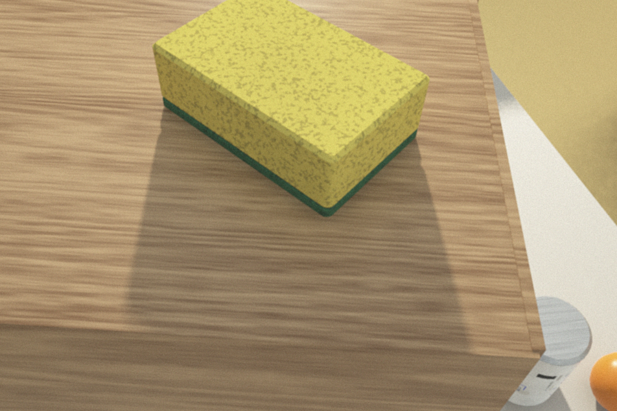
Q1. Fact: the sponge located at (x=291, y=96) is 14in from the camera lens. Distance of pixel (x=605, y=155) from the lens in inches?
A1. approximately 100.3in

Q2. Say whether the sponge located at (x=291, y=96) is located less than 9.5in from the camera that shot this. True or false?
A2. false

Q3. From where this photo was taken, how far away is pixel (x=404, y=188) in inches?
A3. approximately 15.1in

